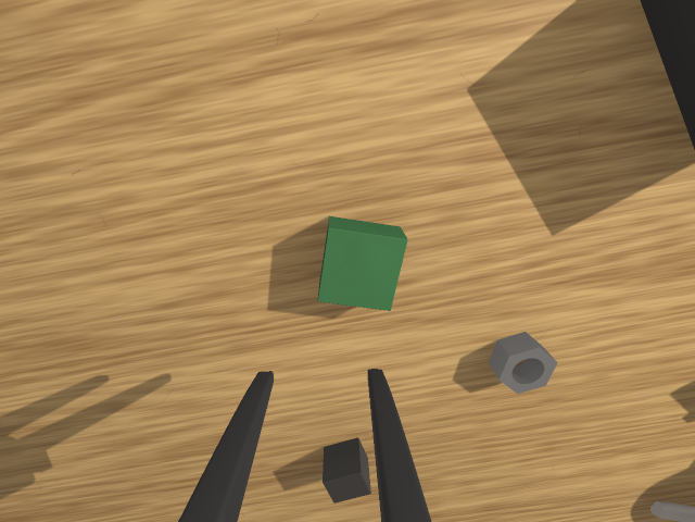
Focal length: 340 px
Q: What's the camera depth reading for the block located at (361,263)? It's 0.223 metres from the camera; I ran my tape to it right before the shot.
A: 0.223 metres
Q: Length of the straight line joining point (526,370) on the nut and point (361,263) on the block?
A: 0.181 metres
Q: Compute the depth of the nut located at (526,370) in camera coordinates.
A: 0.288 metres
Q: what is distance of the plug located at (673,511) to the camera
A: 0.365 metres
